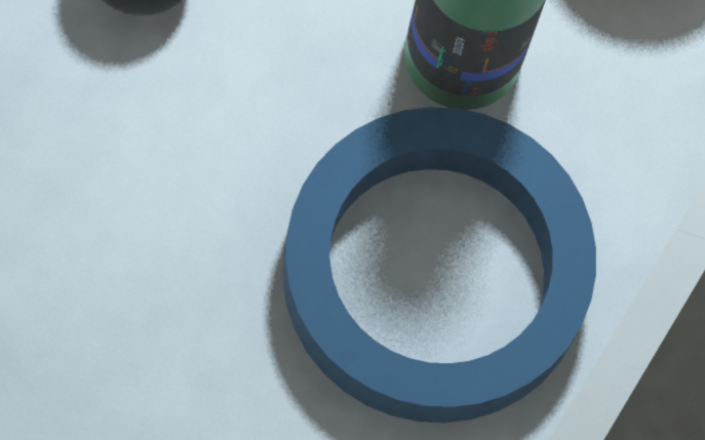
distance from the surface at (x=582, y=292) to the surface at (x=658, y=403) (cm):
4.8
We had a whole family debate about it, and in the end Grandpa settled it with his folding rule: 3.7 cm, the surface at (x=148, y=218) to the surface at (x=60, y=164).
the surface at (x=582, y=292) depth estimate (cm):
104.1
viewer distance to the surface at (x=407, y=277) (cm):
106.4
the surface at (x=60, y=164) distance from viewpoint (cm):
106.7
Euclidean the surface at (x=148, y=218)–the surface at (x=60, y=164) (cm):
3.7
